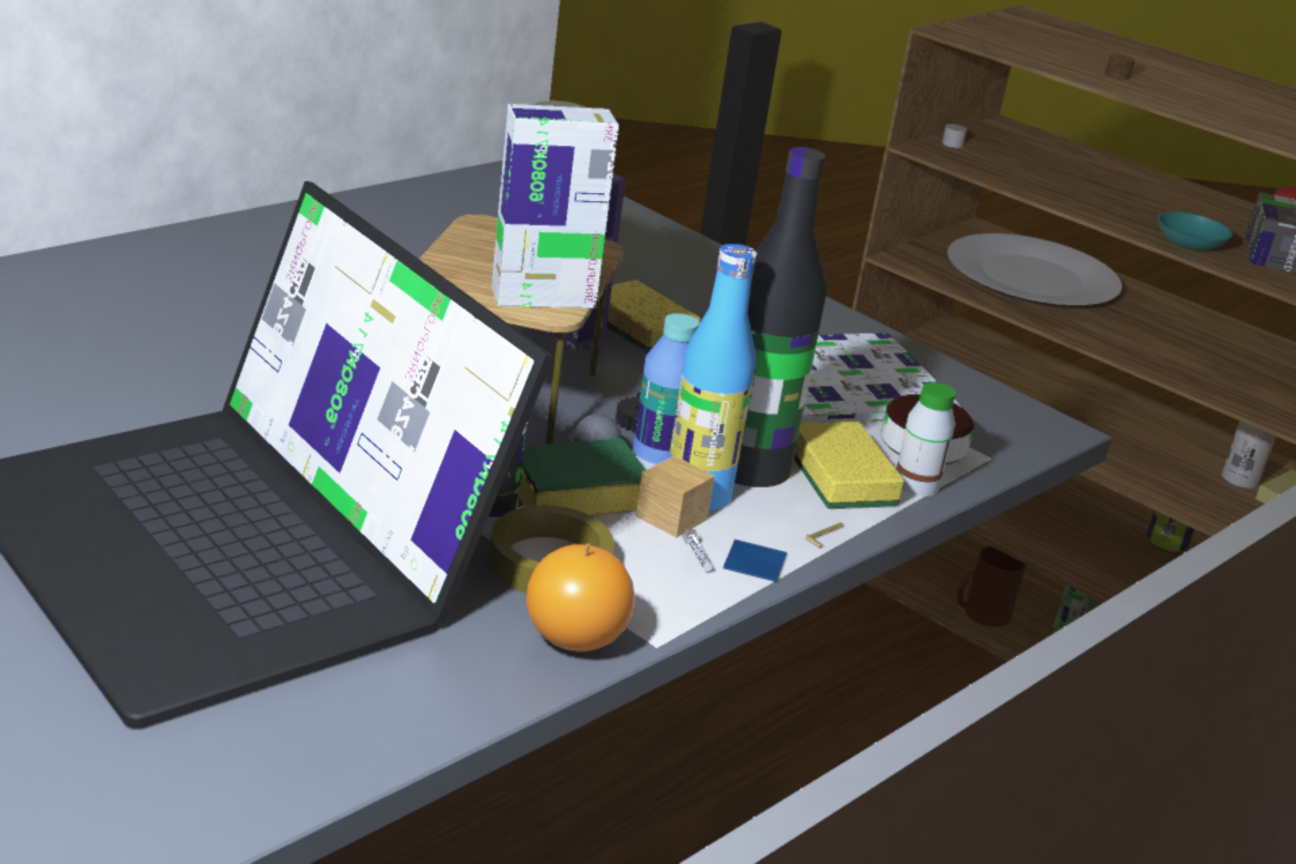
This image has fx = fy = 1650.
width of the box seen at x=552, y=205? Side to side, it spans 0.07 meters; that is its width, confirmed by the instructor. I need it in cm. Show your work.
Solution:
Real span ≈ 7.0 cm (your figure)
So the width is 7.0 cm.
